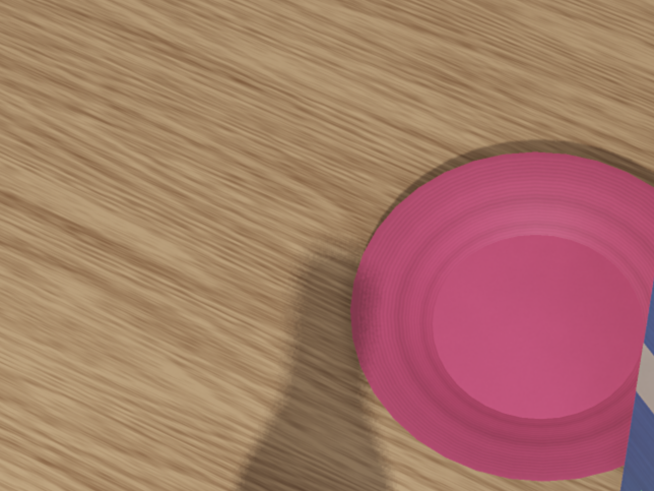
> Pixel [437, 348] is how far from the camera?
1.007 m
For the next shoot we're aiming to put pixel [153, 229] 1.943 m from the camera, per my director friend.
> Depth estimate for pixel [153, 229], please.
1.051 m
